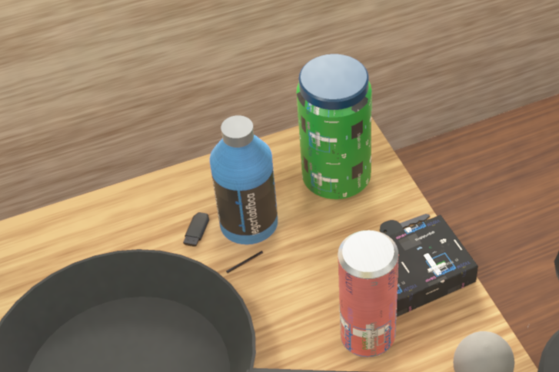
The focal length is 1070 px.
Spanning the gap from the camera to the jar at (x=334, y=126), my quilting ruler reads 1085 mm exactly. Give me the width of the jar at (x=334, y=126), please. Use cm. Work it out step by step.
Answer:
Depth = 108.5 cm (as stated)
Edge pixels: (299, 126), (371, 126)
Apparent size = 371 - 299 = 72 px
Physical size = depth × apparent size / focal length = 108.5 × 72 / 1070 = 7.3 cm
